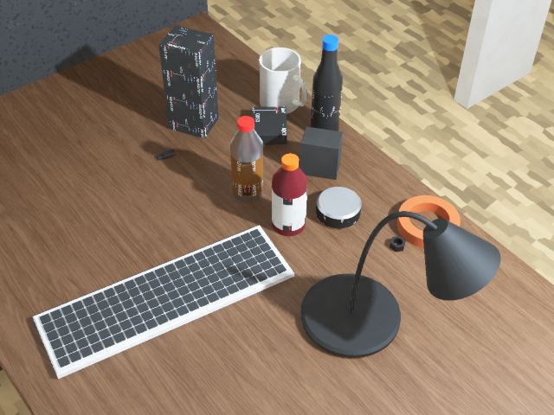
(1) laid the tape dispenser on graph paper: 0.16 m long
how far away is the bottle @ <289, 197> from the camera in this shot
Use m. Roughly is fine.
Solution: Around 1.4 m
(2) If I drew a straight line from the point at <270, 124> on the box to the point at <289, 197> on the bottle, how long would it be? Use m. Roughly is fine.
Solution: Around 0.3 m
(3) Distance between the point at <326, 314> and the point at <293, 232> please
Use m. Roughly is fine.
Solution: Around 0.2 m
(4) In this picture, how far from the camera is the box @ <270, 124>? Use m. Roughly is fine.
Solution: Around 1.7 m
